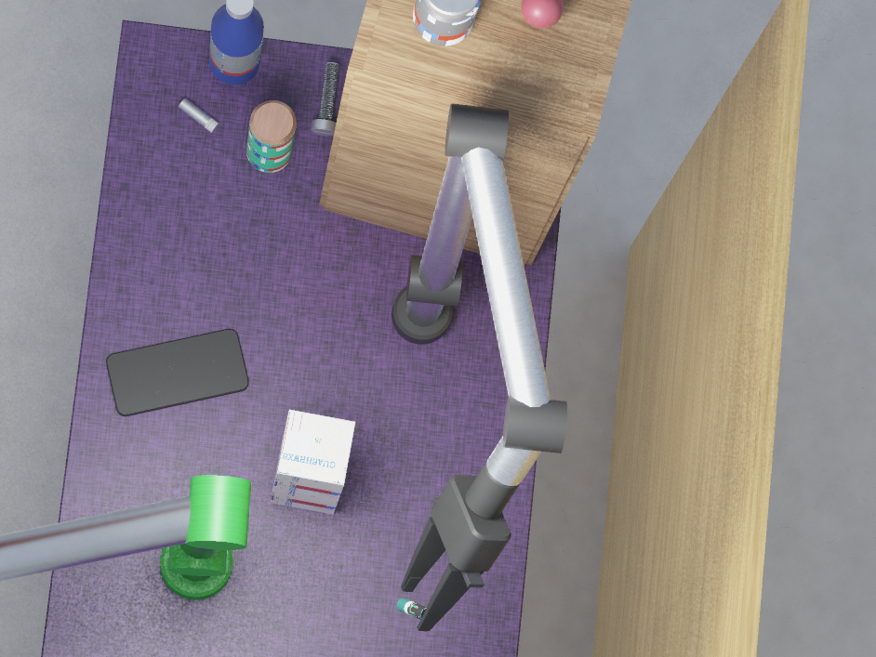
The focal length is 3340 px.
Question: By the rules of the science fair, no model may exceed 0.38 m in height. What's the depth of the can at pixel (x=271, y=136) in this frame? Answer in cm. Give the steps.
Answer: Physical size ≈ 5.2 cm
Edge pixels: (248, 132), (293, 140)
Size in pixels = √((293 - 248)² + (140 - 132)²) = 46 px
Depth = focal length × physical size / size in pixels = 3340 × 5.2 / 46 = 377.6 cm
